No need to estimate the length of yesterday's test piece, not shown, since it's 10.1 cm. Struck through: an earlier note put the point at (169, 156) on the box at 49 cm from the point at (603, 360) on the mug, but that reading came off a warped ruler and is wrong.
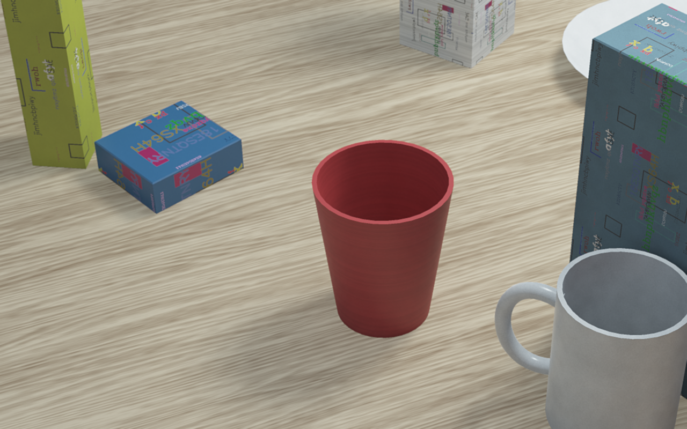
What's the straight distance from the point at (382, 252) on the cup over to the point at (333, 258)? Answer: 4 cm.
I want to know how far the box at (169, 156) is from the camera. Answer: 100.9 cm.
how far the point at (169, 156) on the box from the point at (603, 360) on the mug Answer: 38.3 cm.
